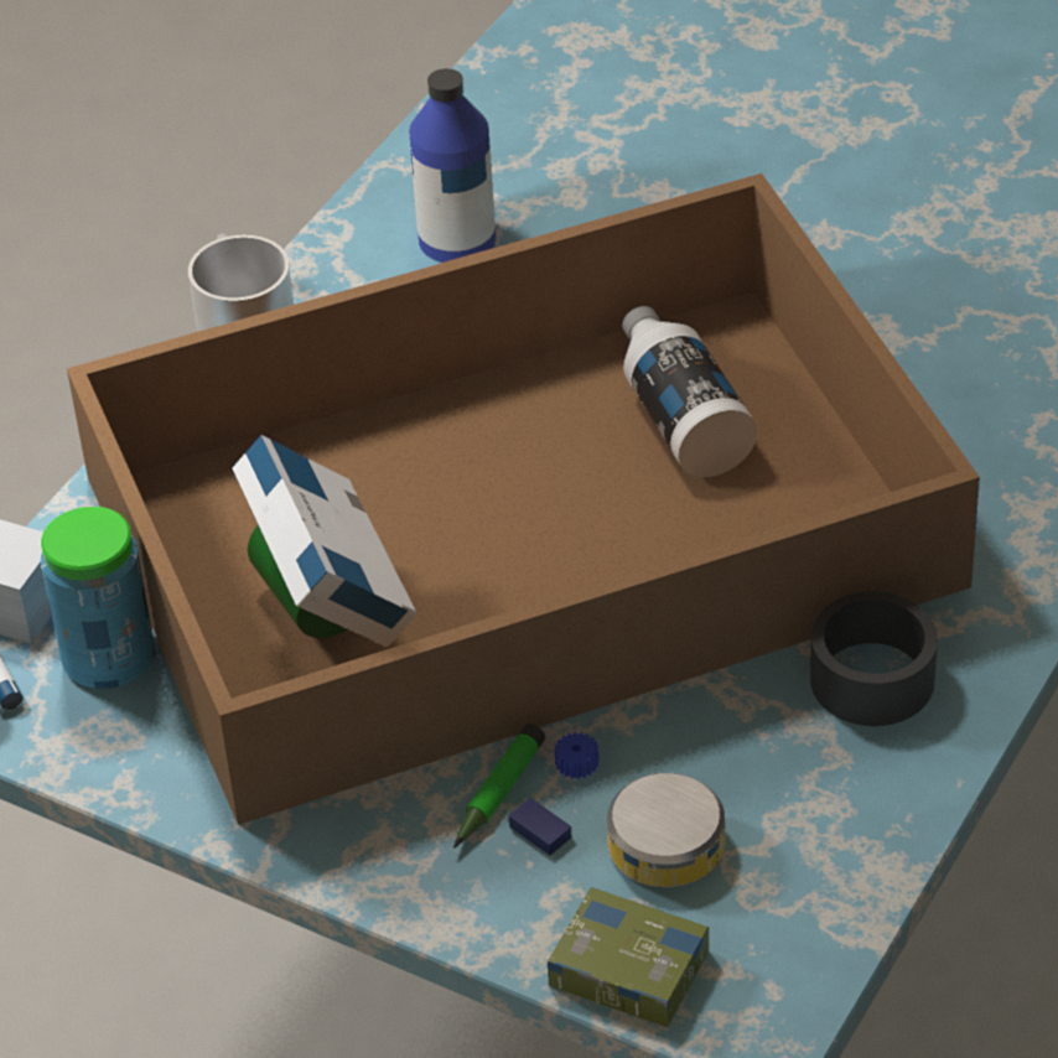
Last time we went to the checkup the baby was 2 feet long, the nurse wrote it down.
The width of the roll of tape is 0.3 feet.
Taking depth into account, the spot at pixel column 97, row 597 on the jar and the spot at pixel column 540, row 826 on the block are 1.2 feet apart.
